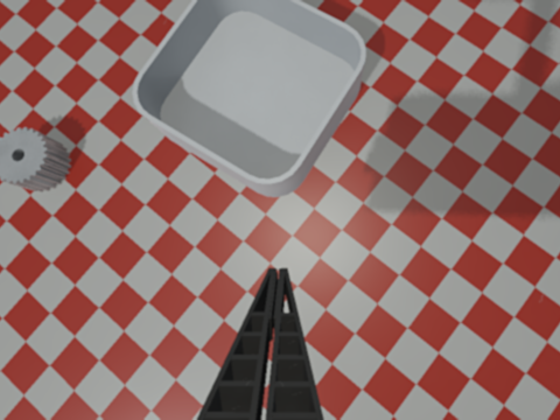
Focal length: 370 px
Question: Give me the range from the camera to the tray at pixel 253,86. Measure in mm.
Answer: 254

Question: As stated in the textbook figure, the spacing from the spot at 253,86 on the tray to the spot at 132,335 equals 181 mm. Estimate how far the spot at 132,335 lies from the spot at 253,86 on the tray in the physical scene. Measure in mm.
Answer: 181

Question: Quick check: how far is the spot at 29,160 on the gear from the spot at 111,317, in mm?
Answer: 112

